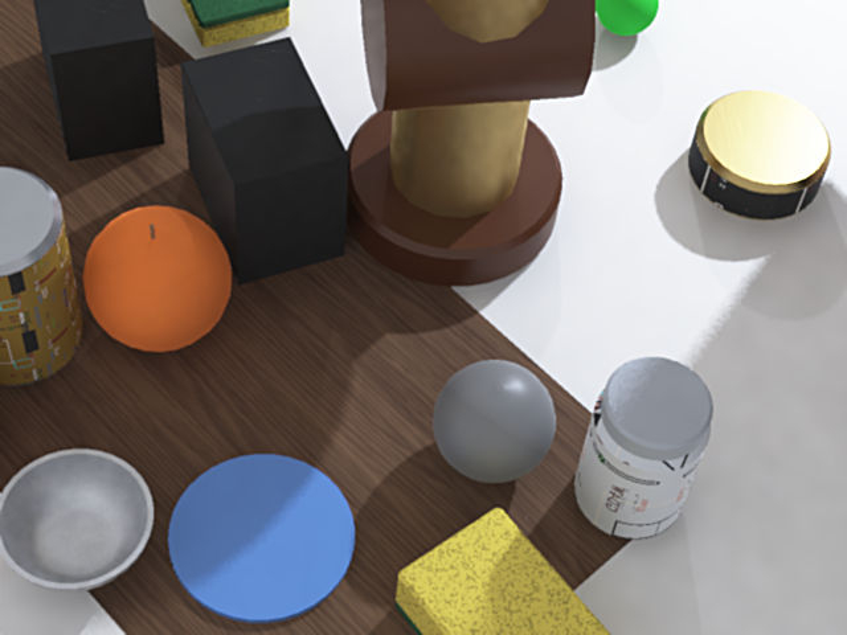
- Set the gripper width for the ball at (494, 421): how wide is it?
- 0.065 metres
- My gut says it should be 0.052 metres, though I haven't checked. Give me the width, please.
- 0.065 metres
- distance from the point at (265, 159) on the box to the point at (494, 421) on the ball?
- 0.195 metres
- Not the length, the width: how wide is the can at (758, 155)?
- 0.082 metres
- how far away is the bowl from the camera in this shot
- 0.88 metres
